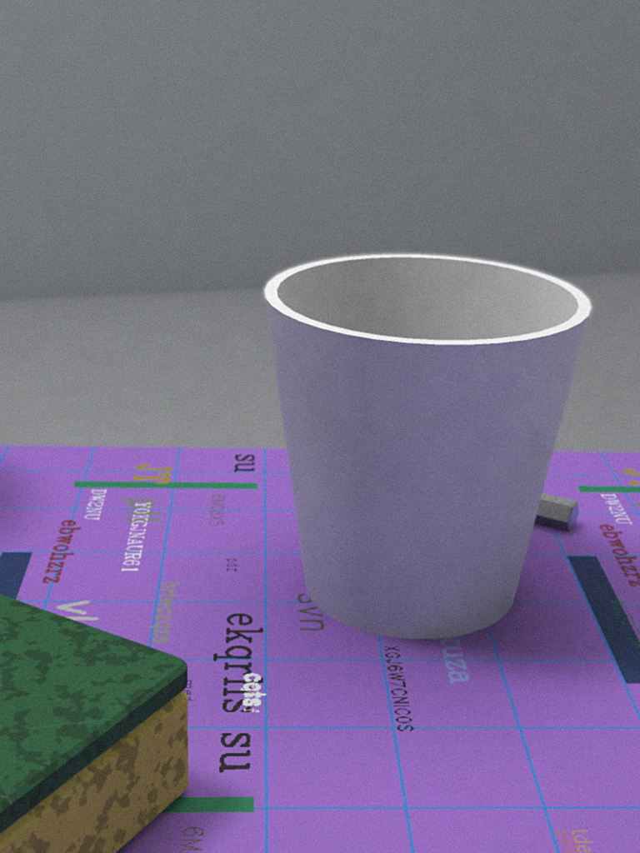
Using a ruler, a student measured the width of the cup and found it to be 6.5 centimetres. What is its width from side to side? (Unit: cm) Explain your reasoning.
Actual span = 6.5 cm (as stated)
So the width is 6.5 cm.
